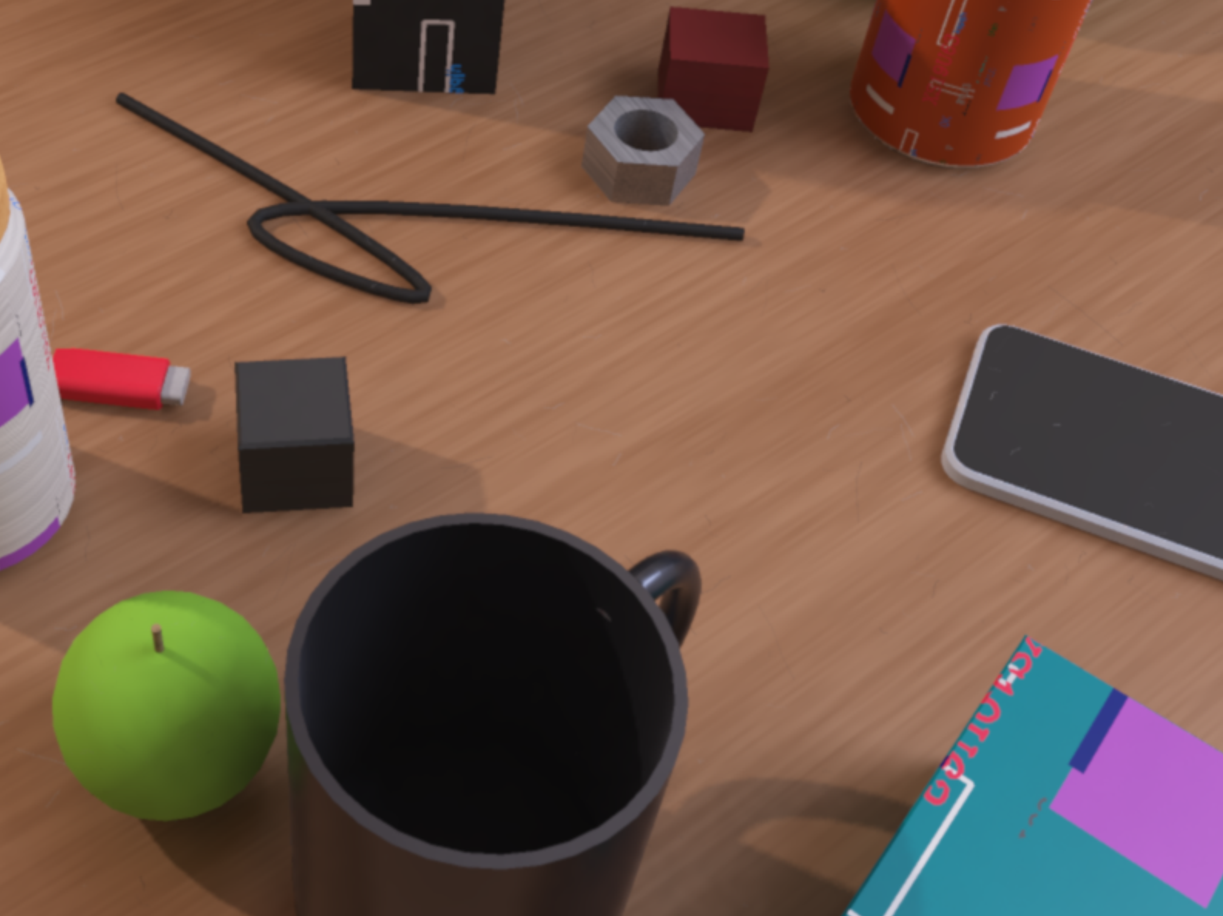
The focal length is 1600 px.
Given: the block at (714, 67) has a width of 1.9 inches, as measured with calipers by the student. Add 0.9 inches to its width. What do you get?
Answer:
2.8 inches
